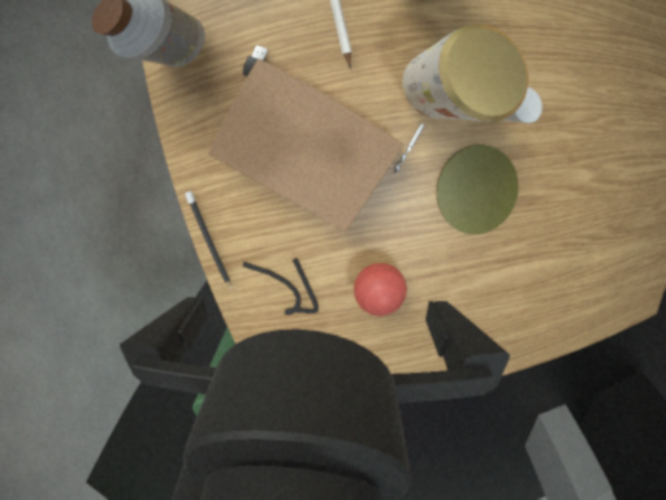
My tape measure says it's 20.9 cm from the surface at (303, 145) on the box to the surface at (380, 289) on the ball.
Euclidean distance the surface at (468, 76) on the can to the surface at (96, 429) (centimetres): 102.1
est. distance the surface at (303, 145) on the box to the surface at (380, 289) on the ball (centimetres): 20.9
